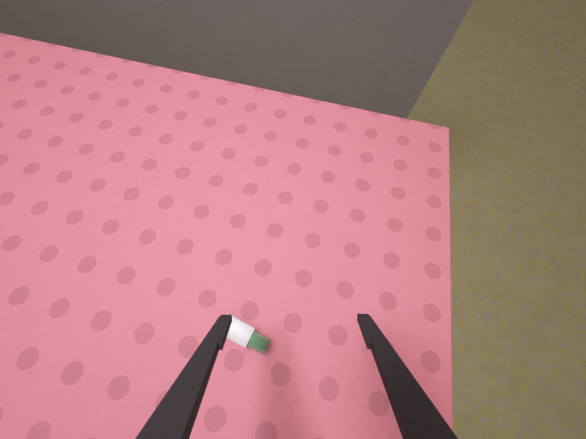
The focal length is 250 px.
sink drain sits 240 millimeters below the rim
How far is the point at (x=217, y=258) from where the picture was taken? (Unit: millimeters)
236 millimeters
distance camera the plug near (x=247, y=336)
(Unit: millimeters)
199 millimeters
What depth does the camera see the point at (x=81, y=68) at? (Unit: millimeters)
342 millimeters
